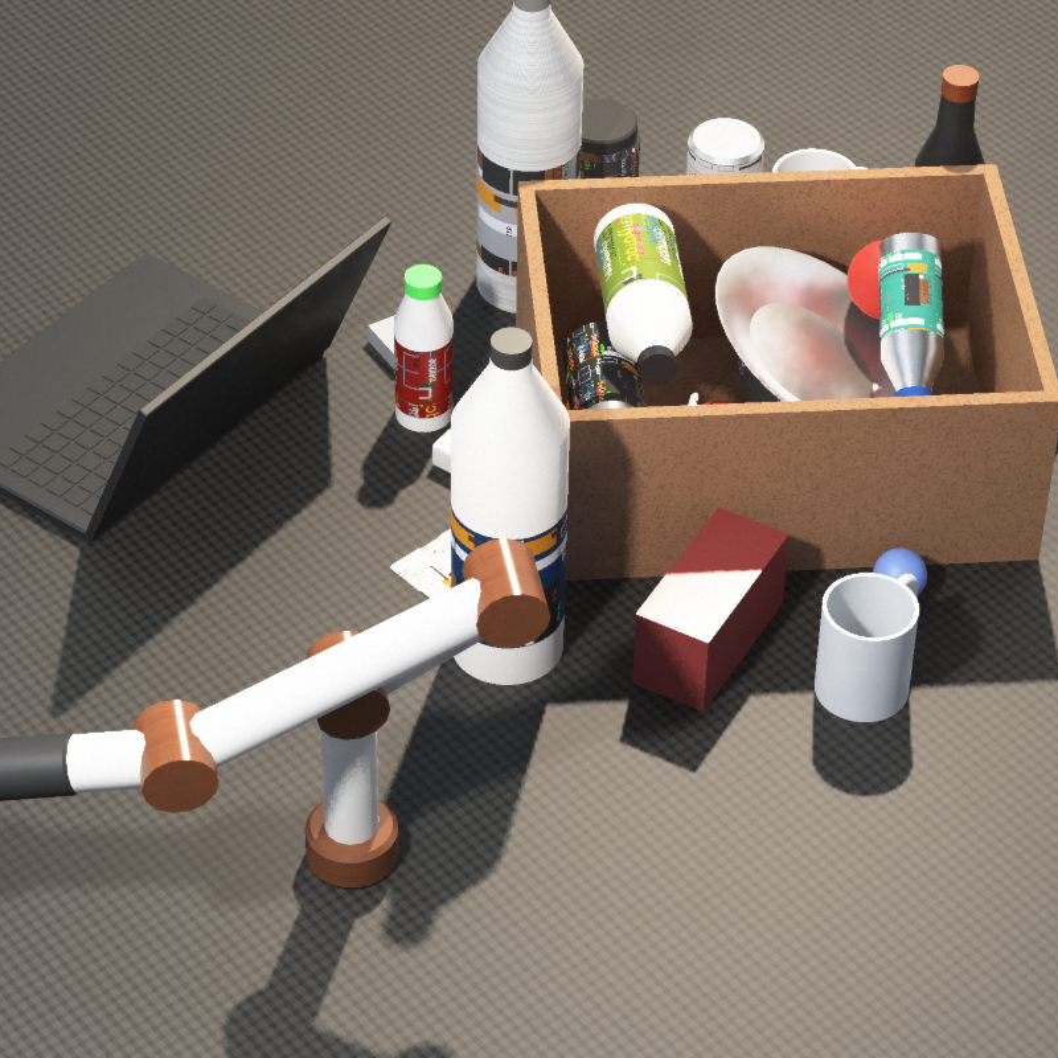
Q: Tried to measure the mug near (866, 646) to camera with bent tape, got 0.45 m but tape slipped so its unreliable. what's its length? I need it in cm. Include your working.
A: Distance ≈ 271.1 cm
Edge pixels: (859, 721), (873, 574)
Apparent span = √((873 - 859)² + (721 - 574)²) = 148 px
Focal length ≈ 3540 px
Physical span = distance × apparent span / focal length = 271.1 × 148 / 3540 = 11.3 cm
